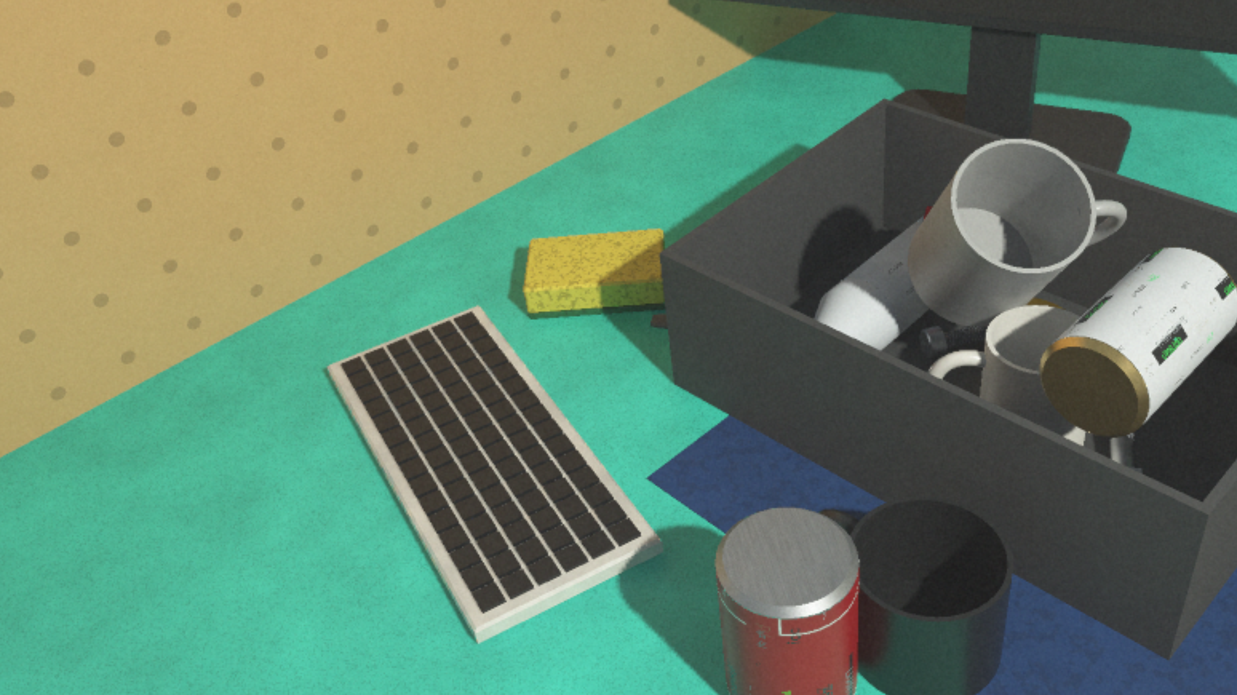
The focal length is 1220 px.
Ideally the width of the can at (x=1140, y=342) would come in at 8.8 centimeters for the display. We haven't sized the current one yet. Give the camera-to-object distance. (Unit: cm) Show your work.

Actual span ~ 6.4 cm
Edges: (1099, 299), (1182, 381)
Apparent span = sqrt((1182 - 1099)**2 + (381 - 299)**2) = 117 px
Distance = focal length * actual span / apparent span = 1220 * 6.4 / 117 = 66.7 cm
